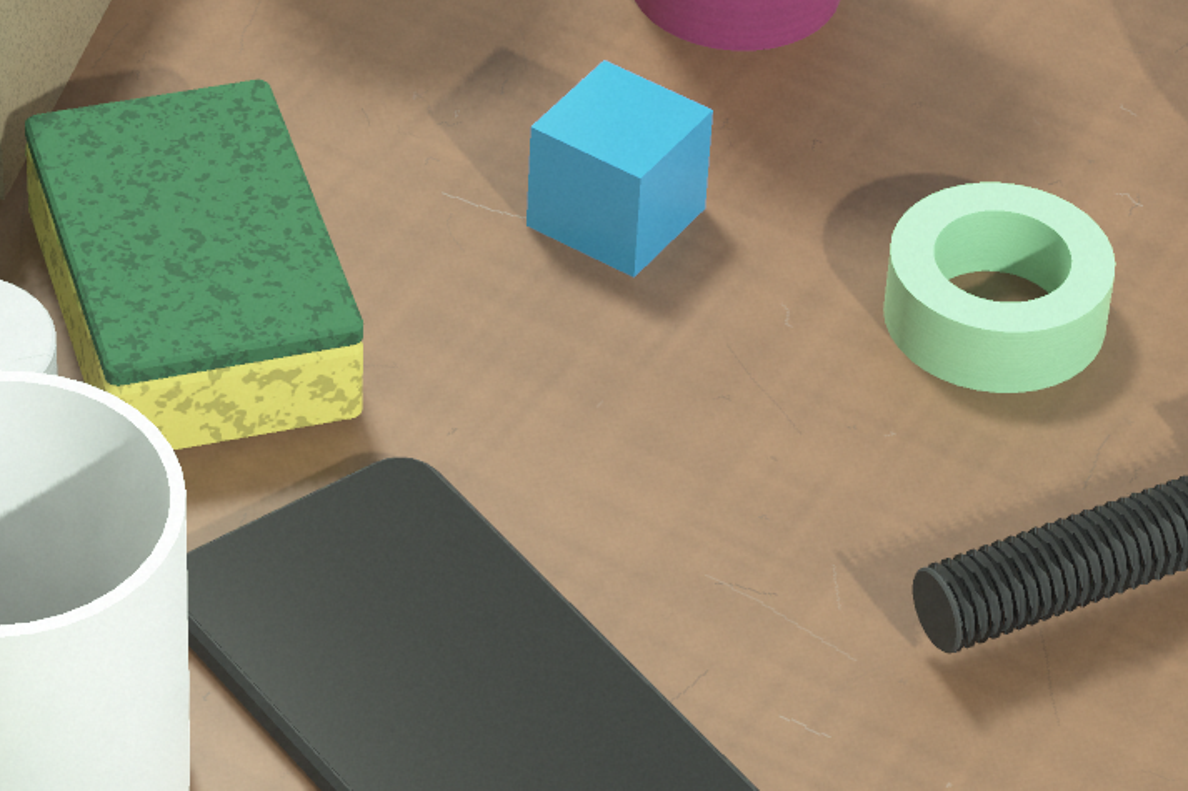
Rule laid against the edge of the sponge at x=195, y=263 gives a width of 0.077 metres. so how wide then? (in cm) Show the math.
Real size ≈ 7.7 cm, as given
Answer: 7.7 cm
